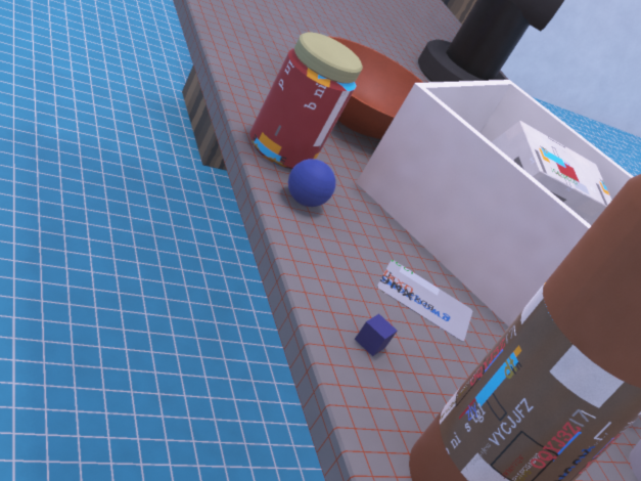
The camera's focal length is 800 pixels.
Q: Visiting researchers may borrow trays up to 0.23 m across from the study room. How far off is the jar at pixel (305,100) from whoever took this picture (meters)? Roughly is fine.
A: The z-distance from the camera to the jar at pixel (305,100) is 0.71 m.
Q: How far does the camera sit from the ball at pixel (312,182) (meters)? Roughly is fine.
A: The ball at pixel (312,182) sits 0.7 m from the camera.
